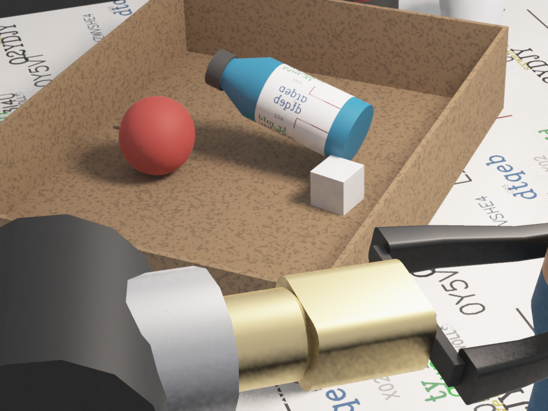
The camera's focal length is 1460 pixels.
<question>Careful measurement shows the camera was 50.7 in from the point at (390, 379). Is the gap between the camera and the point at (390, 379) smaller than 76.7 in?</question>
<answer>yes</answer>
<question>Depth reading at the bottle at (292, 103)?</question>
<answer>60.3 in</answer>
